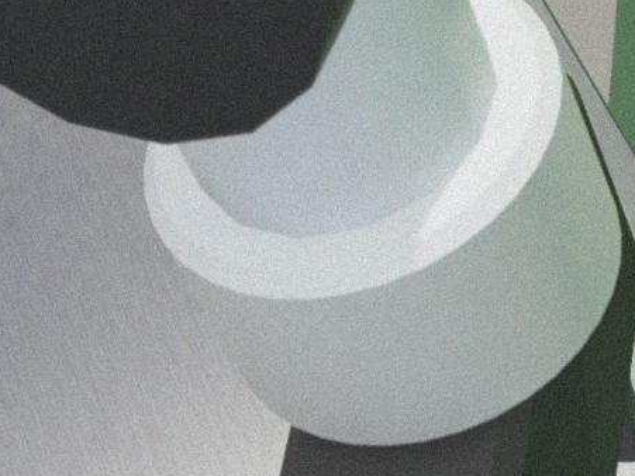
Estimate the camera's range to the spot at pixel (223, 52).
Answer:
around 0.366 m
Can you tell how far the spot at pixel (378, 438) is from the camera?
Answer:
around 0.444 m
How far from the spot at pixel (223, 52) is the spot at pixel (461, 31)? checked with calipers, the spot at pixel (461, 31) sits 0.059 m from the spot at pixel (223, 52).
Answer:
0.059 m
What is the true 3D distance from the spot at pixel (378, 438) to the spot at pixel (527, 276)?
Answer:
around 0.041 m
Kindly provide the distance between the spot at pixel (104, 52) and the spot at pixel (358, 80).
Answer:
around 0.043 m
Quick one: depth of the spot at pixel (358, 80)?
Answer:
around 0.399 m
